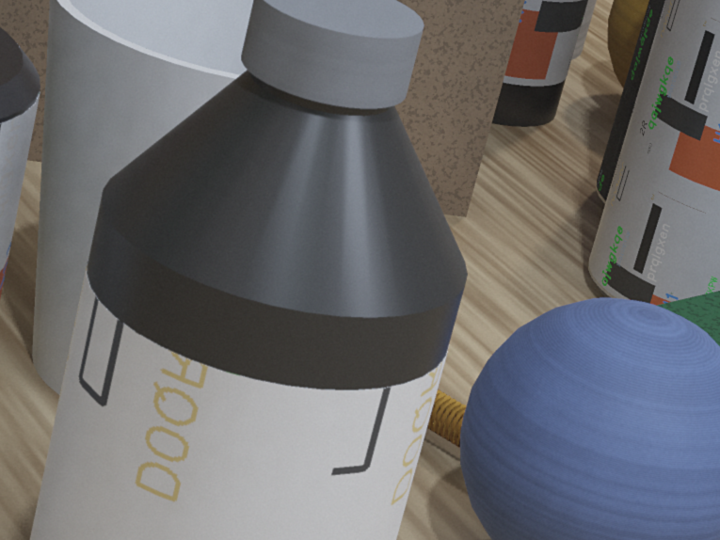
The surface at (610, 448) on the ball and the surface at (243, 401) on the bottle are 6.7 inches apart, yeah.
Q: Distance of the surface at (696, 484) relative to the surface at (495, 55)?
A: 13.2 inches.
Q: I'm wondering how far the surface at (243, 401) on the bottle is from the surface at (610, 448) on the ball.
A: 6.7 inches.
